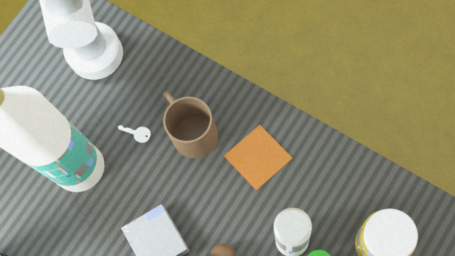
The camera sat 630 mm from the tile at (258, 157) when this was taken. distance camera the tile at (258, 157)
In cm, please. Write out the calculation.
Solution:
Depth ≈ 63.0 cm (from the question)
No estimate is needed, so the answer is 63.0 cm.
